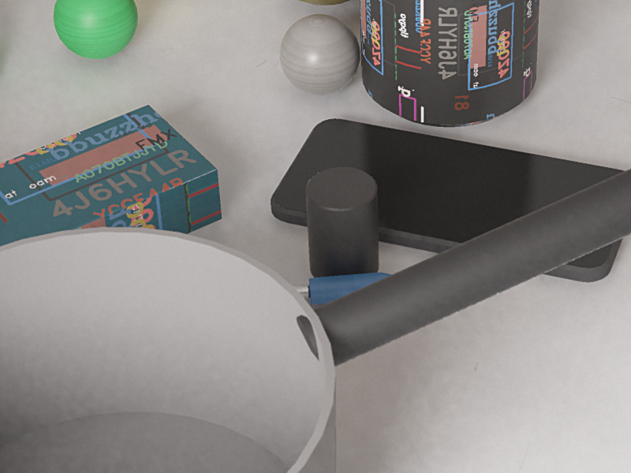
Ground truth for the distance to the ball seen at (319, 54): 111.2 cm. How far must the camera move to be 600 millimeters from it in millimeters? 512
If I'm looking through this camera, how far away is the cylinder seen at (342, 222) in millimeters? 975
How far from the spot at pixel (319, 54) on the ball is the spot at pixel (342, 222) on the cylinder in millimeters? 171
